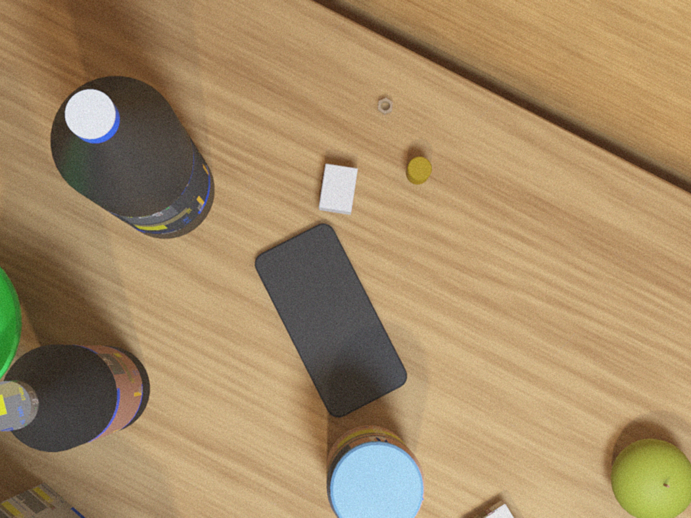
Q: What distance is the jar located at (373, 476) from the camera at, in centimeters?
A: 80.2 cm
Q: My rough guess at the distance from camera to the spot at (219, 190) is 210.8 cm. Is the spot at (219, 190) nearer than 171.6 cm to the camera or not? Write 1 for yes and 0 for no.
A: 1
